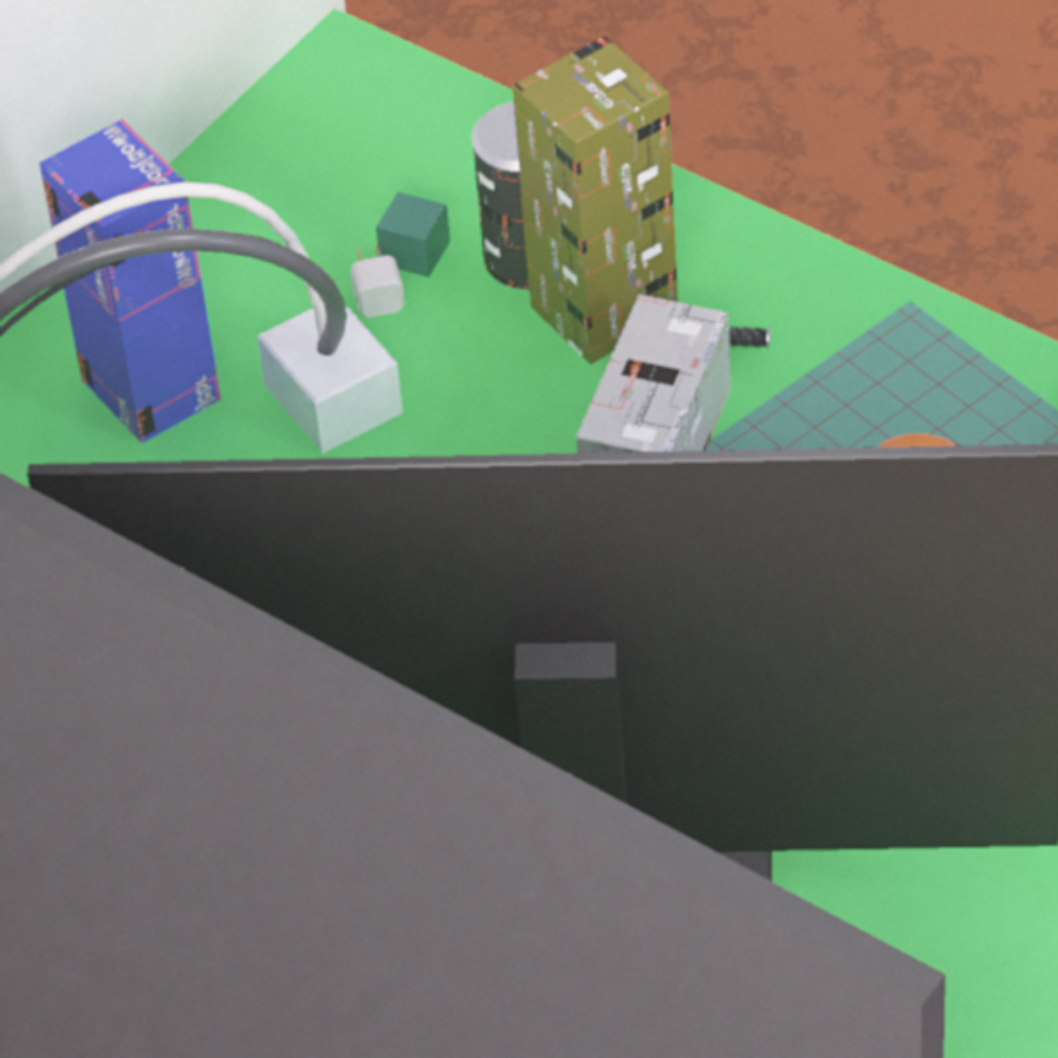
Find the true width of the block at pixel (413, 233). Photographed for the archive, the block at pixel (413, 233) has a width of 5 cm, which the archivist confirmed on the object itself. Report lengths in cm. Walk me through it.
Actual size = 5.0 cm (as stated)
No estimate is needed, so the answer is 5.0 cm.
